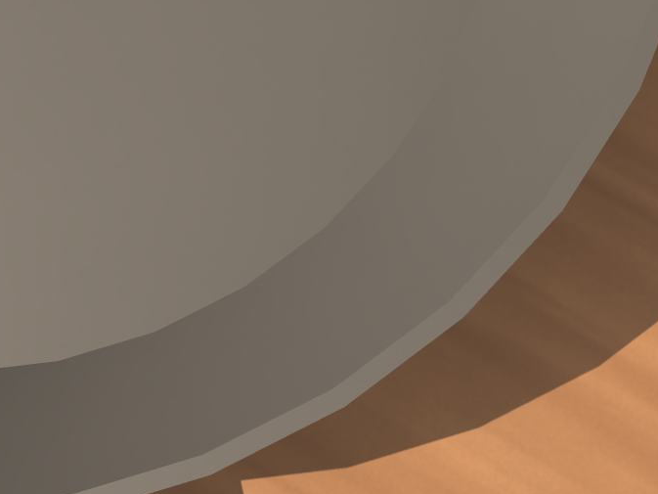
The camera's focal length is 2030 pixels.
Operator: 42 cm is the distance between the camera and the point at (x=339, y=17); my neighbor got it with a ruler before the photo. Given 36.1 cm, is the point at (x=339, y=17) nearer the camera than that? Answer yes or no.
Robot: No
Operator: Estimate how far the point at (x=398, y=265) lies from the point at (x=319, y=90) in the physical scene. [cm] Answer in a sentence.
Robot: It comes to 5.3 cm.
